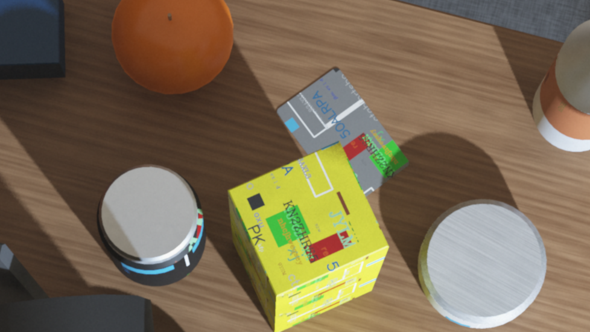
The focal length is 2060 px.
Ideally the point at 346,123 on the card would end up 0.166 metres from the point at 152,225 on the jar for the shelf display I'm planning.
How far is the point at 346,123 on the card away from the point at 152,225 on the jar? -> 0.19 metres
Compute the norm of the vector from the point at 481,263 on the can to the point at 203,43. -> 0.238 metres
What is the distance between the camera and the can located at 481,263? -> 1.387 metres
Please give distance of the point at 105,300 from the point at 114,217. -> 0.317 metres
